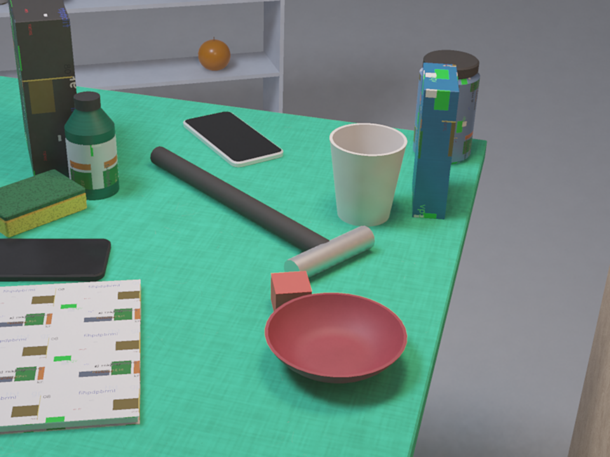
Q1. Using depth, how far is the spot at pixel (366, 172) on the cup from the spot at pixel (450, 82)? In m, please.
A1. 0.138 m

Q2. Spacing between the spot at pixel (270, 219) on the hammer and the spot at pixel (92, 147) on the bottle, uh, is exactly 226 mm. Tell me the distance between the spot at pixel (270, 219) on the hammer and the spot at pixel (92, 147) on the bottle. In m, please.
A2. 0.226 m

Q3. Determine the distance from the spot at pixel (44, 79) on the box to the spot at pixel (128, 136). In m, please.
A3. 0.207 m

